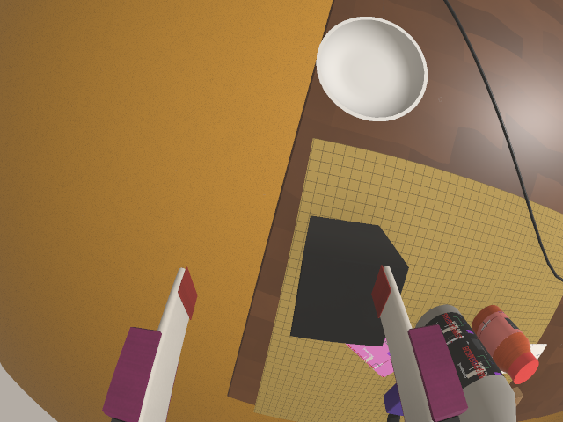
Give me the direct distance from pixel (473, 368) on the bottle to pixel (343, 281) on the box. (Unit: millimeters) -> ~136 mm
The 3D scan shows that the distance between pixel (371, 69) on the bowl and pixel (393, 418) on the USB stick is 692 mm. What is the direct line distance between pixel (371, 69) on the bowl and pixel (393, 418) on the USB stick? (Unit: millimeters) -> 692 mm
